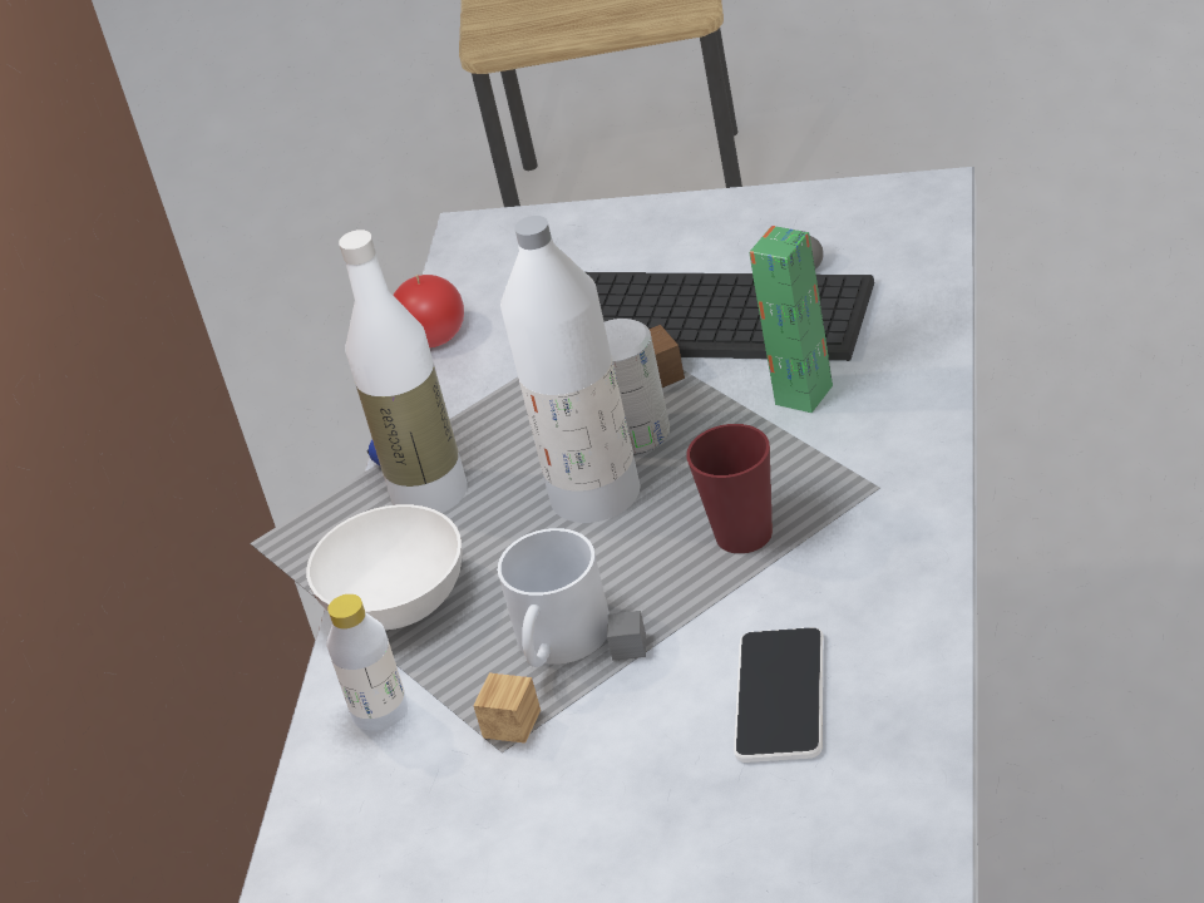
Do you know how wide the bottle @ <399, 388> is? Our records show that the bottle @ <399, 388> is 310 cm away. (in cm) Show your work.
Distance from the camera: about 310.0 cm (from the question)
Opposite edges: (355, 384), (432, 361)
Size in pixels = sqrt((432 - 355)^2 + (384 - 361)^2) = 80 px
Focal length: about 2440 px
Actual size = distance from the camera * size in pixels / focal length = 310.0 * 80 / 2440 = 10.2 cm
